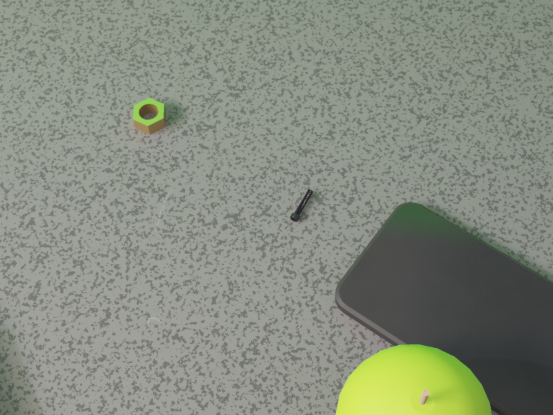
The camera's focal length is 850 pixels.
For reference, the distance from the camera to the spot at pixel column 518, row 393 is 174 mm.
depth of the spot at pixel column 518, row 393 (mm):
174
